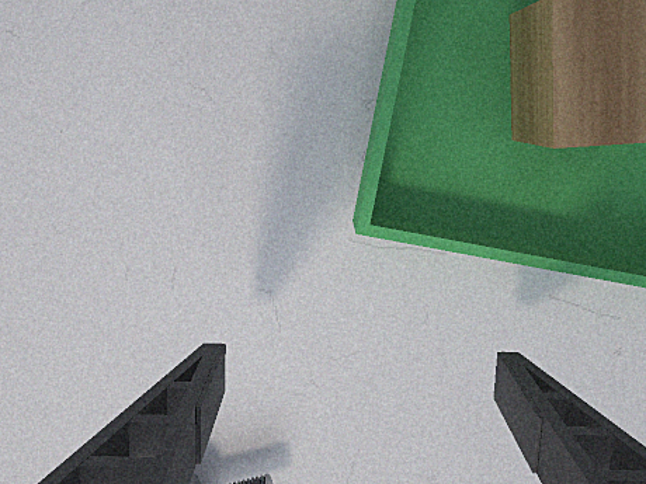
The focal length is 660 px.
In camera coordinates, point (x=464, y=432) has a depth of 0.19 m.
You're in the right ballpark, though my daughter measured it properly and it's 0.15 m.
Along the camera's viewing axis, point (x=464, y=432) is 0.15 m out.
